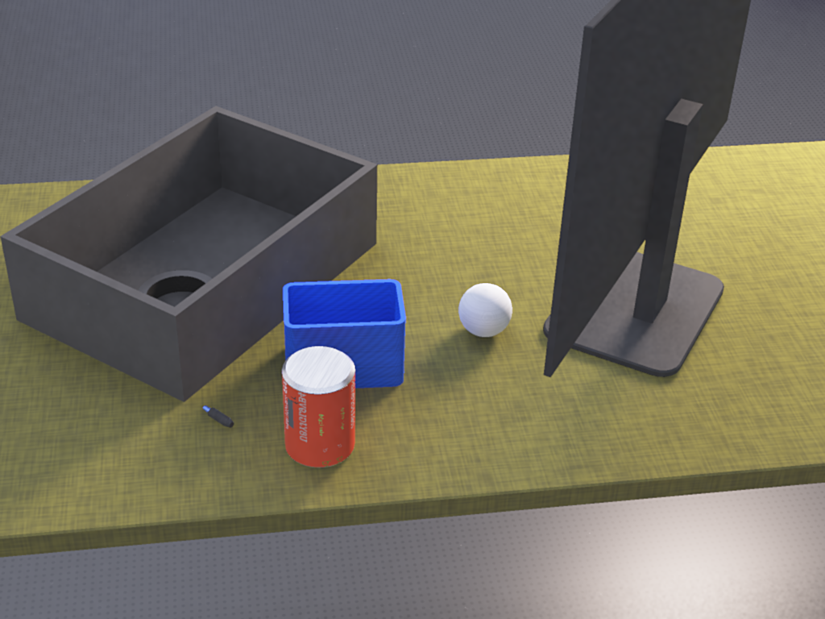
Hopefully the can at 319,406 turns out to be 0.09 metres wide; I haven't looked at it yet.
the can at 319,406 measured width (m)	0.07
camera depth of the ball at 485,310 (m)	1.51
